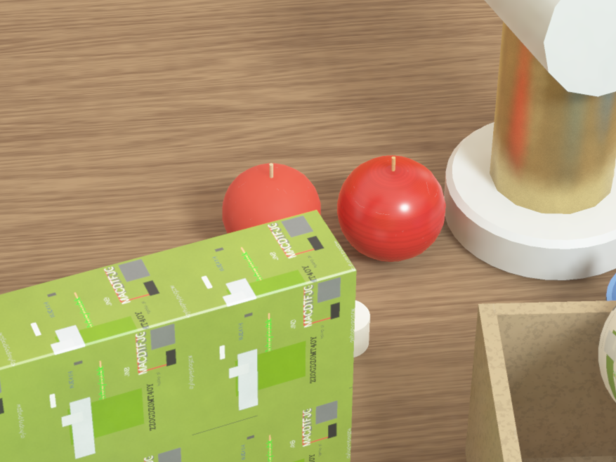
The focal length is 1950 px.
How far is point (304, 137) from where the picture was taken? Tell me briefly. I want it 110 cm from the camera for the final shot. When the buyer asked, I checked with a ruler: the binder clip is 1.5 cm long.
Close to 138.5 cm.
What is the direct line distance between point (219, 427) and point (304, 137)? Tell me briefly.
About 41.1 cm, straight-line.
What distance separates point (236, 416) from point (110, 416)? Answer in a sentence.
I get 7.2 cm.
